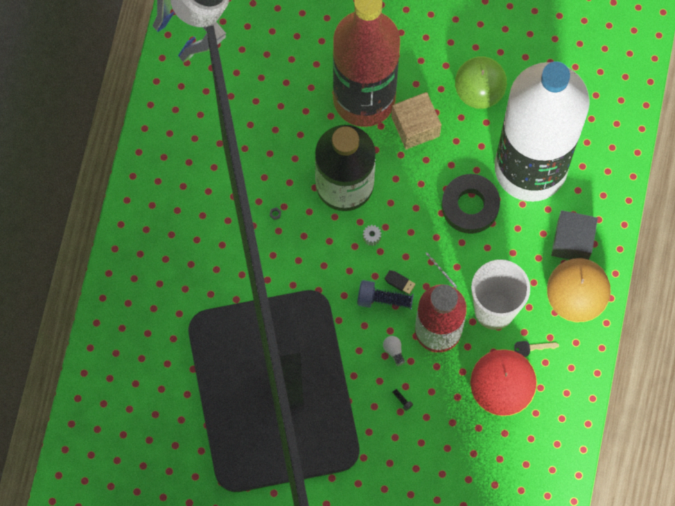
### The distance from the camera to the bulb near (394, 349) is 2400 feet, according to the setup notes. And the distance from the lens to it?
Roughly 8.5 feet. The 2400 feet figure must have the wrong number or unit.

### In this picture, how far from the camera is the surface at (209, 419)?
Roughly 8.5 feet.

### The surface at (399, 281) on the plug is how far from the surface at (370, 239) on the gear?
Roughly 0.2 feet.

